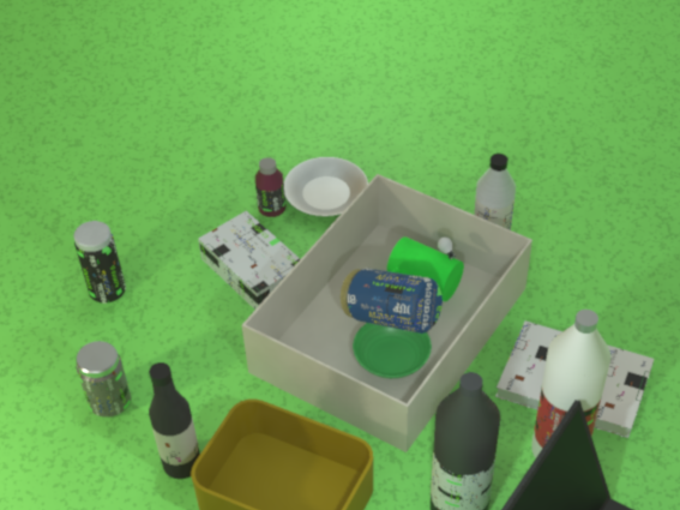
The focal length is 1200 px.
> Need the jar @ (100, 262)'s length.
0.14 metres
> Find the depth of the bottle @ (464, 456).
1.61 metres
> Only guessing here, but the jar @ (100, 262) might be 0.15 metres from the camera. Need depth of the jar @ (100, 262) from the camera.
1.96 metres
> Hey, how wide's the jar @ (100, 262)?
0.06 metres
